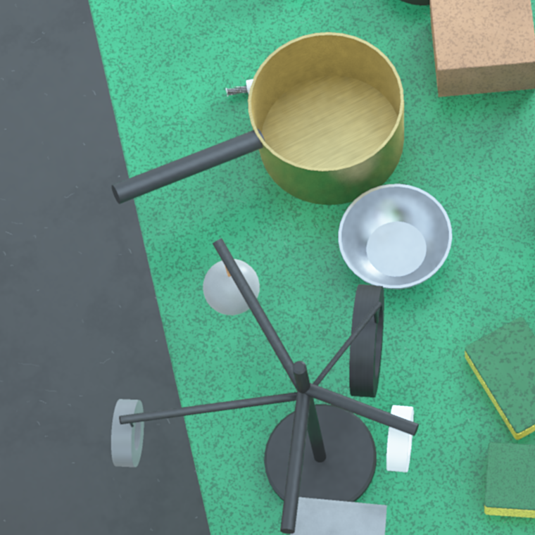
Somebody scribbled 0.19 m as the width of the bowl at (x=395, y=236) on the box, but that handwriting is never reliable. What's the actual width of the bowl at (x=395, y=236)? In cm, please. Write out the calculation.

Distance ~ 221.2 cm
Edge pixels: (338, 236), (451, 236)
Span in pixels = 451 - 338 = 113 px
Focal length ~ 2020 px
Physical span = distance * span in pixels / focal length = 221.2 * 113 / 2020 = 12.4 cm
